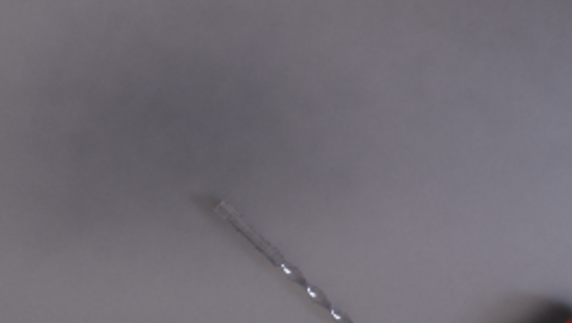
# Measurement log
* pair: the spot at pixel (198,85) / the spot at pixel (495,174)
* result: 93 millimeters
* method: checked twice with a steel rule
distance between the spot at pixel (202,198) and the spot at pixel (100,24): 58 millimeters
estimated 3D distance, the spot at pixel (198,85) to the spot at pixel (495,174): 93 millimeters
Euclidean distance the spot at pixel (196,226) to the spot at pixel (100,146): 37 millimeters
